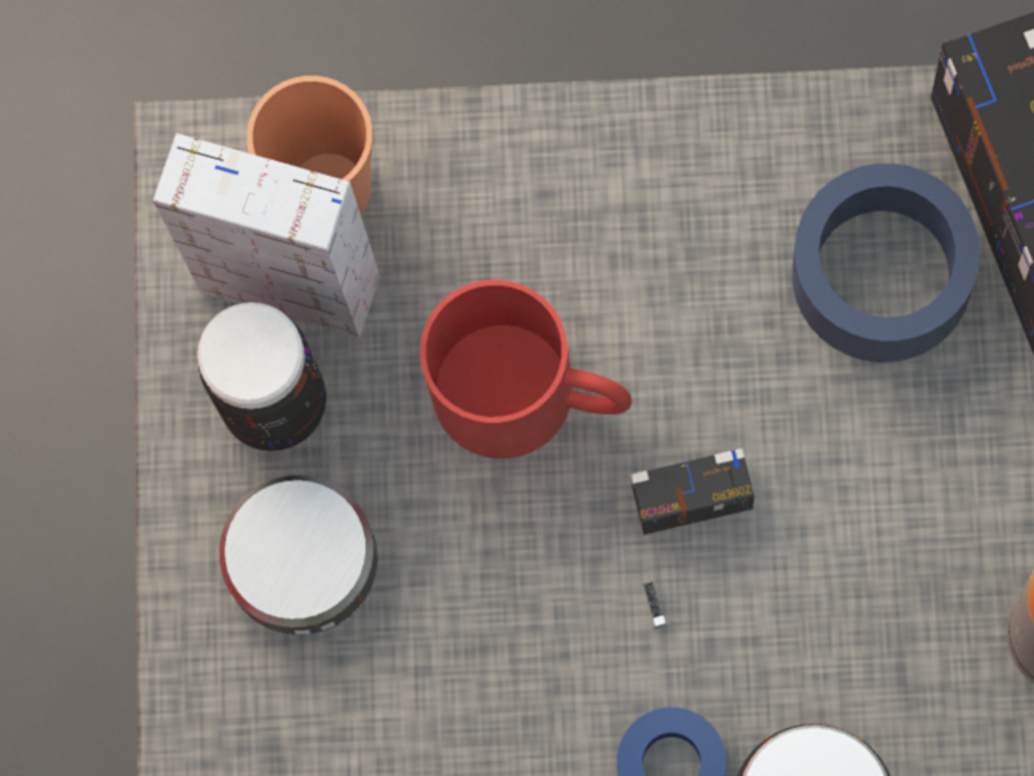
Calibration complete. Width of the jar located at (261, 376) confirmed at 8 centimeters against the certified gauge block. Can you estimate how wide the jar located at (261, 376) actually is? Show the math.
Real size ~ 8.0 cm (from the question)
So the width is 8.0 cm.
